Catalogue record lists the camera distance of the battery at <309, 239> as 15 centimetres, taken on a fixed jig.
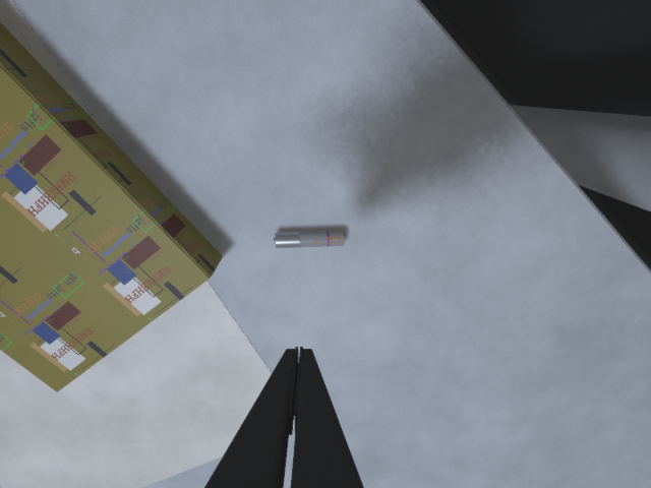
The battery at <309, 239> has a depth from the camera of 15 centimetres.
